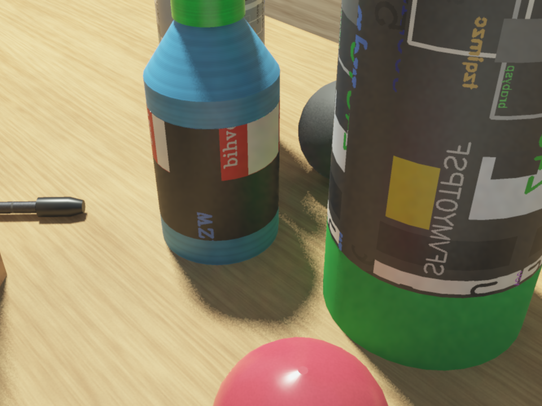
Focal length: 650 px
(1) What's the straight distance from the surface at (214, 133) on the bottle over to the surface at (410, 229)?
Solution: 9.1 cm
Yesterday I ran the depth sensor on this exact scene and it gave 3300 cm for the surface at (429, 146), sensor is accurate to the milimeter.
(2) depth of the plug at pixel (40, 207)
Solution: 32.9 cm
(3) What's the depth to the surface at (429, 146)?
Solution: About 20 cm, going by the photo. Is 3300 cm a typo?
